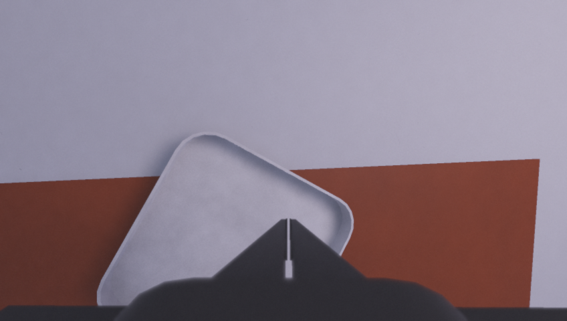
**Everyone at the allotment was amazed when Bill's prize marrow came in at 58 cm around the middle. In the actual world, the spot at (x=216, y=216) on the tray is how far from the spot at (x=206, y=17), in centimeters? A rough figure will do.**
That's roughly 16 cm.

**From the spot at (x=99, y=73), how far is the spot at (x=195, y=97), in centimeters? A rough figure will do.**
It's about 6 cm.

